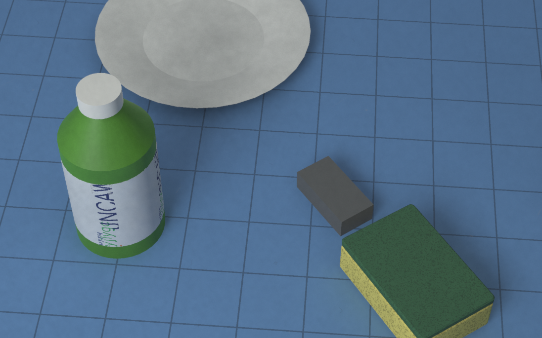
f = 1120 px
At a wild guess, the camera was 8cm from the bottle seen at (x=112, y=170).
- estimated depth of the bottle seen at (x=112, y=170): 75cm.
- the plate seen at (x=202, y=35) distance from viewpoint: 98cm.
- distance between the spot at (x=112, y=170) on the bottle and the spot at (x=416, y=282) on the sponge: 22cm.
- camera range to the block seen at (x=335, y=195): 84cm.
